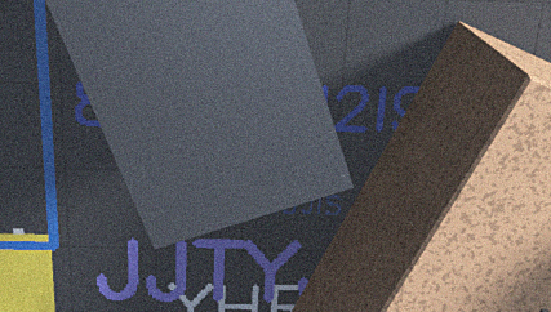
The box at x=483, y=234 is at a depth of 0.181 m.
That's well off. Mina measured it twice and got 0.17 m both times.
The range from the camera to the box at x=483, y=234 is 0.17 m.
